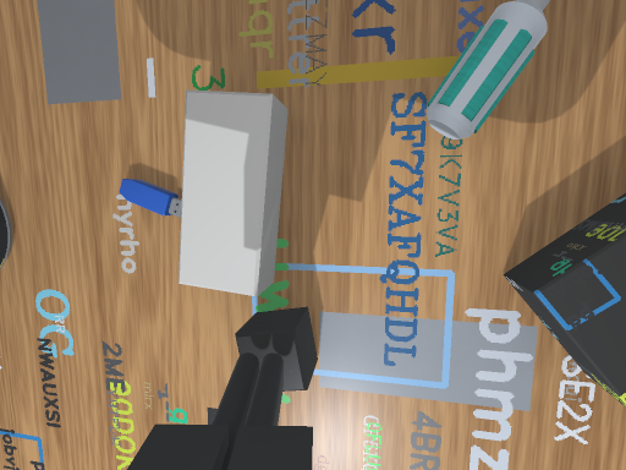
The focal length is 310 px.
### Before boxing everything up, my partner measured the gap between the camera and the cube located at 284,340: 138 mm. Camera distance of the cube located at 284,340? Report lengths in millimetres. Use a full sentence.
The distance from the camera to the cube located at 284,340 is 138 mm.

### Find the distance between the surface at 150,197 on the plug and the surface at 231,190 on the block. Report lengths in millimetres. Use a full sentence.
Measured in 3D, the distance from the surface at 150,197 on the plug to the surface at 231,190 on the block is 58 mm.

